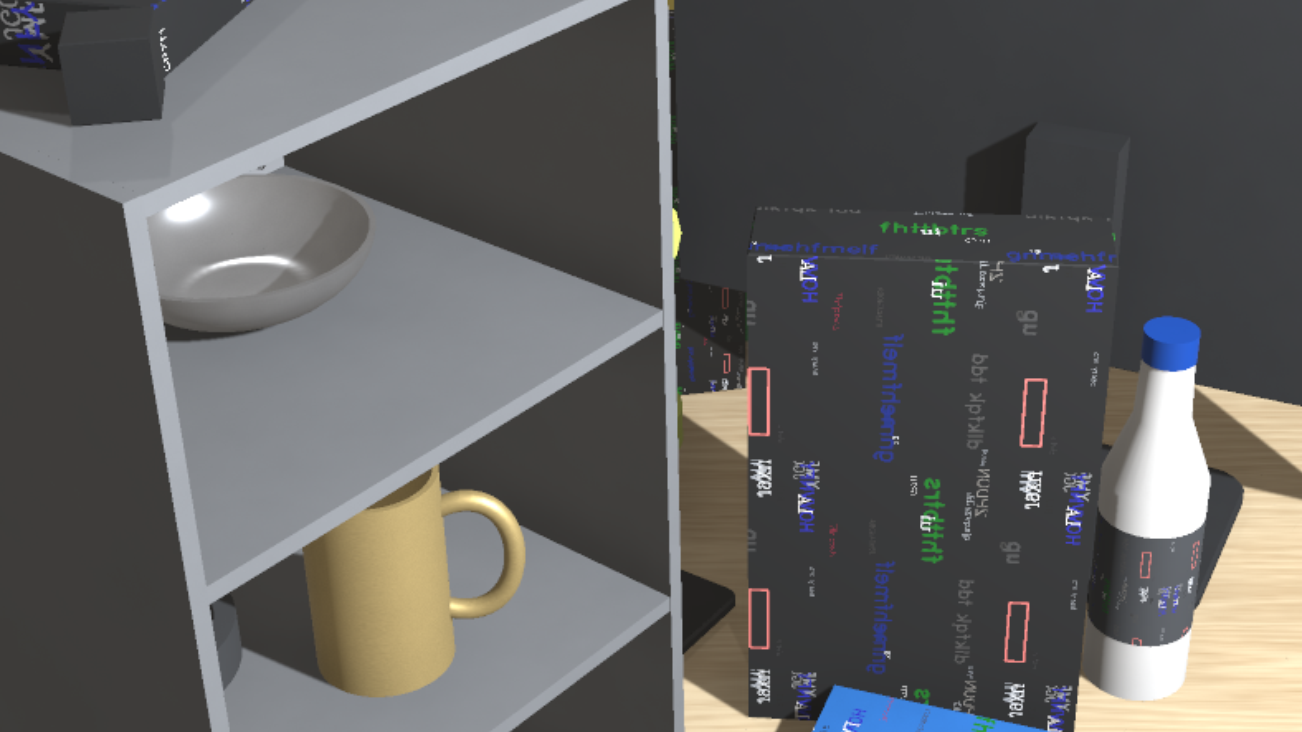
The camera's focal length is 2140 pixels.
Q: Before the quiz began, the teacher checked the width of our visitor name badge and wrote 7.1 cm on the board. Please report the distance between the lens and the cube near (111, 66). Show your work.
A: Physical size ≈ 3.4 cm
Endpoints: (61, 70), (160, 62)
Apparent size = sqrt((160 - 61)^2 + (70 - 62)^2) = 99 px
Depth = focal length * physical size / apparent size = 2140 * 3.4 / 99 = 73.5 cm
